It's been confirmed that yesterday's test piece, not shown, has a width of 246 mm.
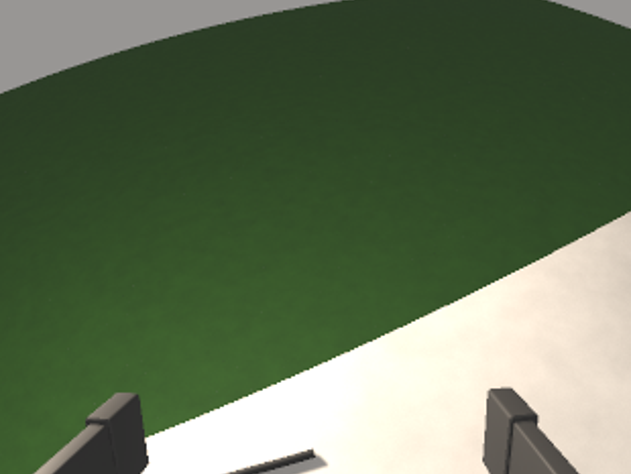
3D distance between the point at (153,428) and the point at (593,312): 1117 mm
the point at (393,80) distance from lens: 2787 mm
